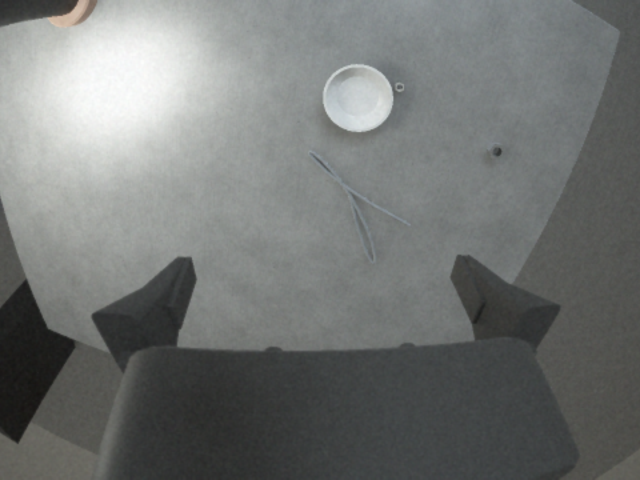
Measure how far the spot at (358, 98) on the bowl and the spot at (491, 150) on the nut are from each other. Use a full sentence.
The Euclidean distance from the spot at (358, 98) on the bowl to the spot at (491, 150) on the nut measures 6.7 inches.
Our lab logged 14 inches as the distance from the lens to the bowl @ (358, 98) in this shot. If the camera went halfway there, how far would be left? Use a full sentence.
It works out to 7 inches.
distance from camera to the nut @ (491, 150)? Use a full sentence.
The nut @ (491, 150) has a depth from the camera of 14.4 inches.
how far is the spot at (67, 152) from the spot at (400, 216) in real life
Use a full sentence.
A string stretched from the spot at (400, 216) to the spot at (67, 152) would measure 18.9 inches.
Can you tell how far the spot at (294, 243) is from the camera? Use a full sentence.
The camera is separated from the spot at (294, 243) by 18.5 inches.
